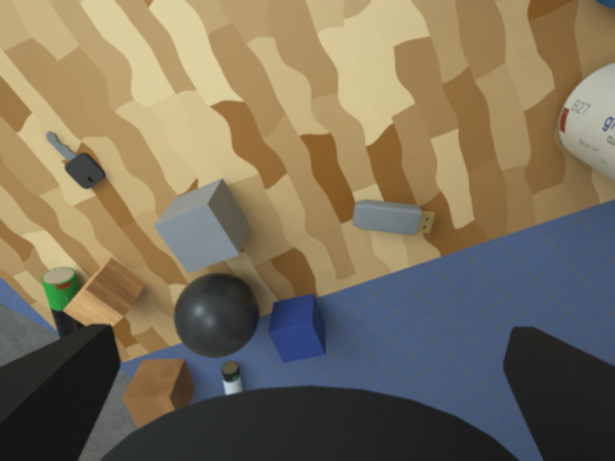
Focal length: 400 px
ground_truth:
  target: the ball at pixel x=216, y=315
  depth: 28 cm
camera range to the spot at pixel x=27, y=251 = 33 cm.
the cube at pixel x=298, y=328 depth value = 31.1 cm.
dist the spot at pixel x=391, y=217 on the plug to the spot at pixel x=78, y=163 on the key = 22.8 cm.
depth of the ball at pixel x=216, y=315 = 28 cm.
